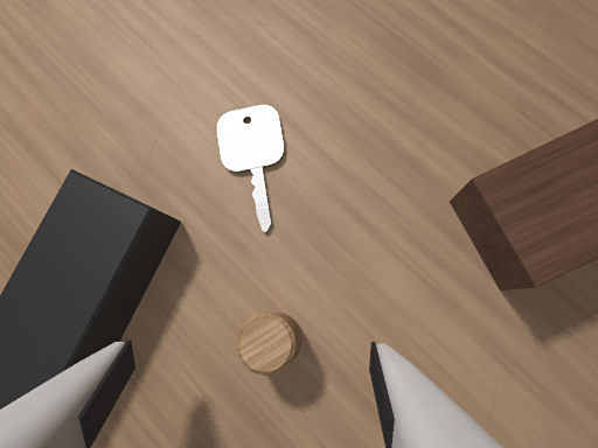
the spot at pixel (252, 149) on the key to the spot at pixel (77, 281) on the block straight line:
85 mm
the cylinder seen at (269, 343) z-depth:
143 mm
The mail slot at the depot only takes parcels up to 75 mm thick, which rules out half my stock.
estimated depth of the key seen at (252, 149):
181 mm
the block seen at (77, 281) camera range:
152 mm
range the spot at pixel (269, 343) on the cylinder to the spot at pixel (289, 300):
30 mm
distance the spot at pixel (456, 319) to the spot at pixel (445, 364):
18 mm
